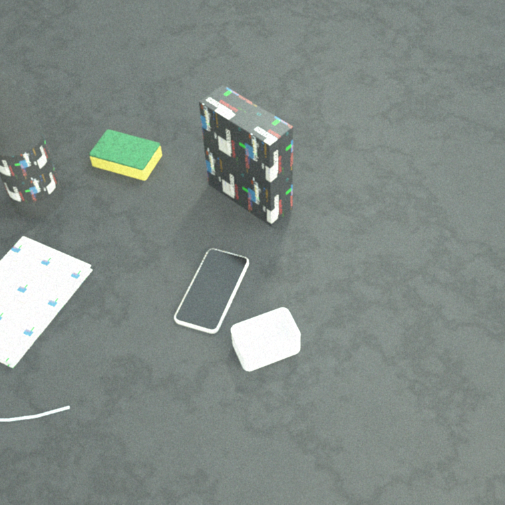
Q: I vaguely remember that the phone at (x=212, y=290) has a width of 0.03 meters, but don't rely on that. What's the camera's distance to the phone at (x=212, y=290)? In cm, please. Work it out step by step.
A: Actual size: about 7.5 cm
Endpoints: (192, 281), (232, 299)
Size in the image = sqrt((232 - 192)^2 + (299 - 281)^2) = 44 px
Focal length: about 770 px
Distance from the camera = focal length * actual size / size in the image = 770 * 7.5 / 44 = 131.2 cm
